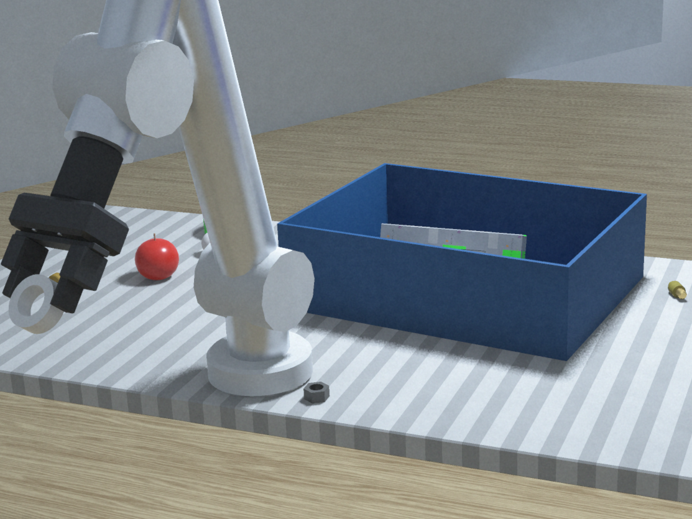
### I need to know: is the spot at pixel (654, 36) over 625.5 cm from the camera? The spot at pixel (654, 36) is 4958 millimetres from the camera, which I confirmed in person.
no

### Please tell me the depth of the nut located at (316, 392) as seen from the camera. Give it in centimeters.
103.6 cm

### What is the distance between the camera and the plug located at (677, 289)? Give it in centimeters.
120.8 cm

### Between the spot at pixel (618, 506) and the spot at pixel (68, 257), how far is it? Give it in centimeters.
121.4 cm

